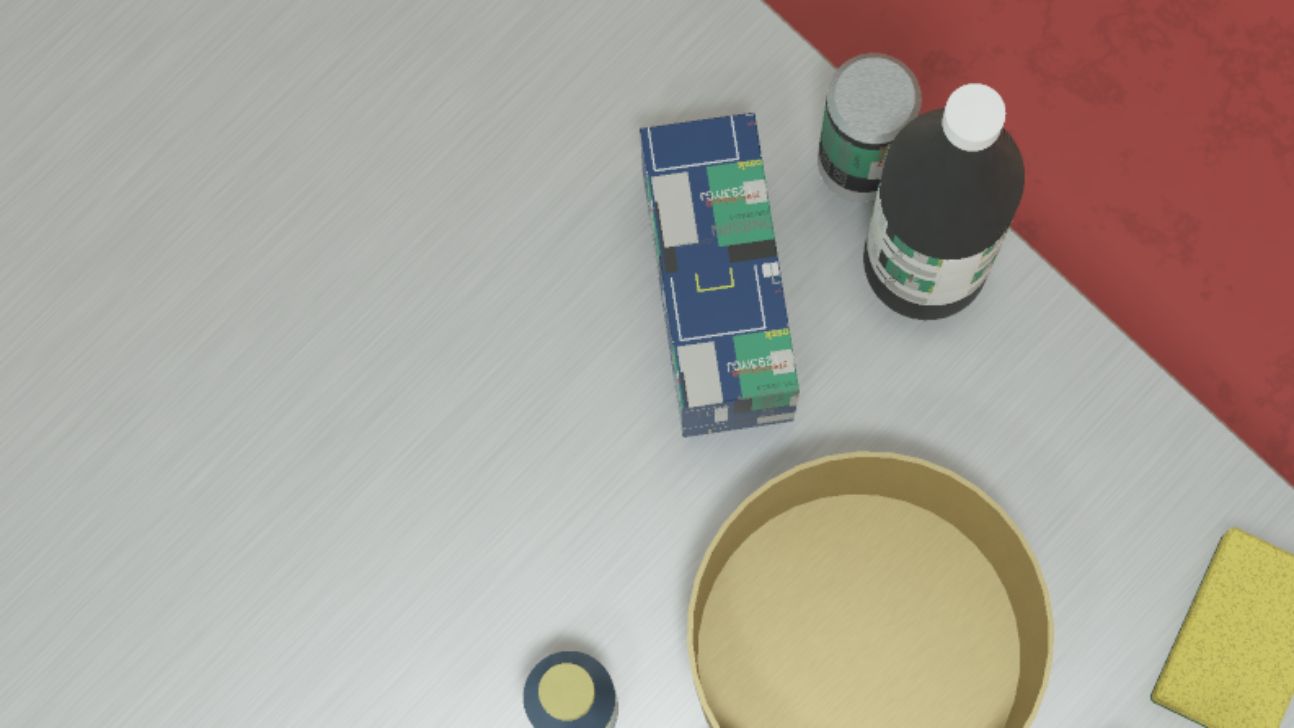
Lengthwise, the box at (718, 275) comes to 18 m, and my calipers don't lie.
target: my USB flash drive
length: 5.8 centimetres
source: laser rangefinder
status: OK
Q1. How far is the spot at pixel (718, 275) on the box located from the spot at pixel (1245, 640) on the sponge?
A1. 37 centimetres

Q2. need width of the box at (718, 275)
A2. 7 centimetres

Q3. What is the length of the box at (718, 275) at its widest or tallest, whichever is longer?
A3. That 18 m doesn't fit this picture. I'd estimate 18 centimetres.

